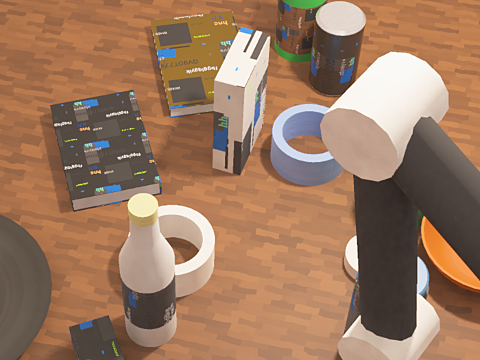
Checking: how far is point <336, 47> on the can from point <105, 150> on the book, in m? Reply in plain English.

roughly 0.34 meters

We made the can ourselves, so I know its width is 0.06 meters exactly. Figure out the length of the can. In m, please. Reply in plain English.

0.12 meters.

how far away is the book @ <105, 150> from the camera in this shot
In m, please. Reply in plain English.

Depth: 1.25 meters.

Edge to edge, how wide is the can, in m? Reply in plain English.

0.06 meters

